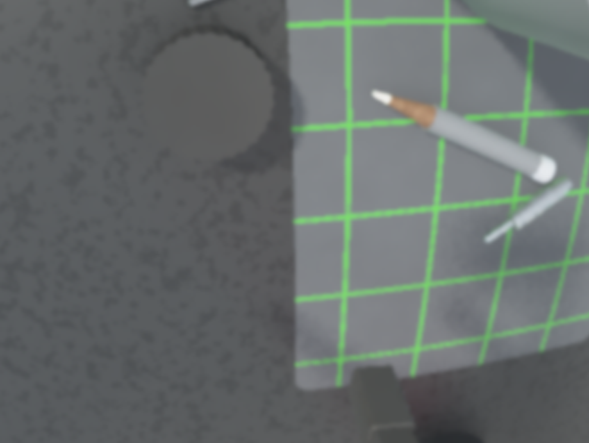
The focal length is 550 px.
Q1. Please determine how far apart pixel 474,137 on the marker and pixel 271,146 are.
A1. Approx. 0.09 metres

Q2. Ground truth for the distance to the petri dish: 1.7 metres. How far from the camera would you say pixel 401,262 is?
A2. Approx. 0.28 metres

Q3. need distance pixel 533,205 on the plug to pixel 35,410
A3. Approx. 0.31 metres

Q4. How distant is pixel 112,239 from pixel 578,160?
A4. Approx. 0.25 metres

